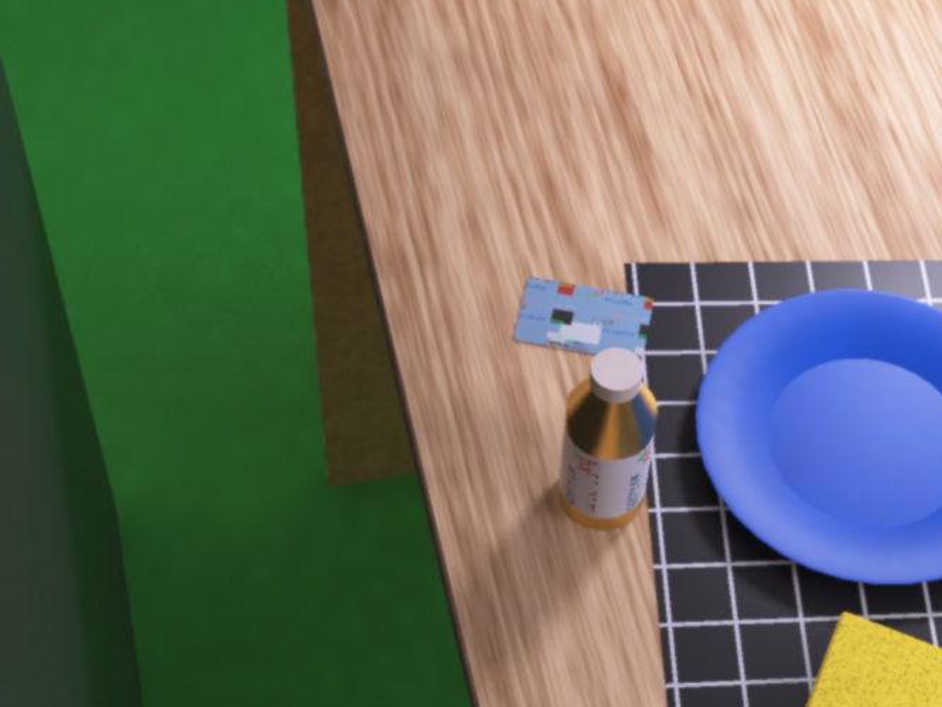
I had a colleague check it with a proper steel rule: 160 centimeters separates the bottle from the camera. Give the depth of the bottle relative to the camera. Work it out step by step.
Depth: about 160.0 cm (from the question)
No estimate is needed, so the answer is 160.0 cm.
